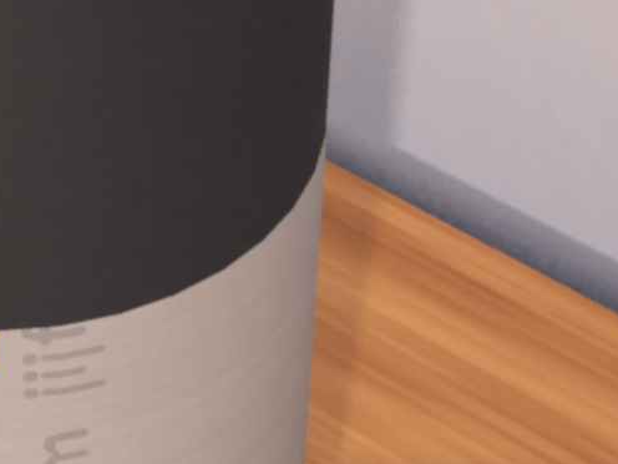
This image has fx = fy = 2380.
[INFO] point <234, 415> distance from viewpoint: 28 centimetres
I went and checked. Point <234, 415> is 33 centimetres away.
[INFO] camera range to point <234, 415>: 33 centimetres
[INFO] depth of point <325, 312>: 55 centimetres
